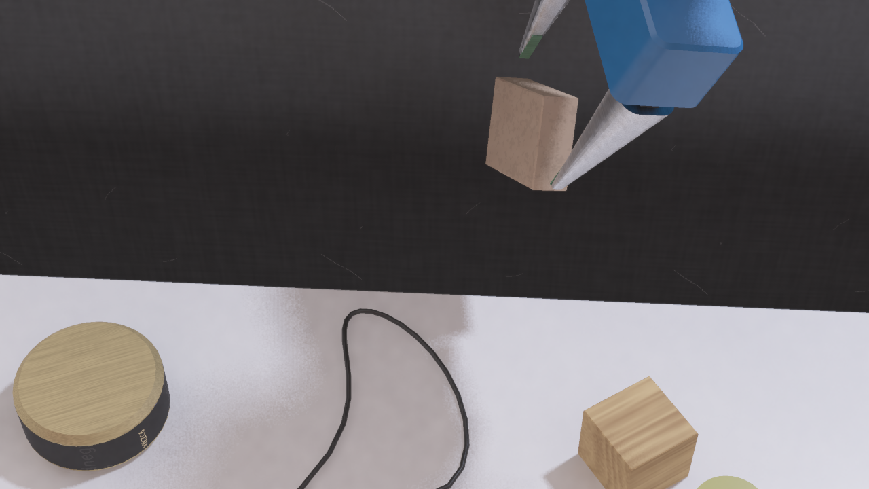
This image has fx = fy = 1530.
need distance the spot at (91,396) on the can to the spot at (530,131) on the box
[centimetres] 29 centimetres
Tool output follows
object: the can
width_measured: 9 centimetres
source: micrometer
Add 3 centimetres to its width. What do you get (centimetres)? 12 centimetres
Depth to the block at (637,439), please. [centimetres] 89 centimetres
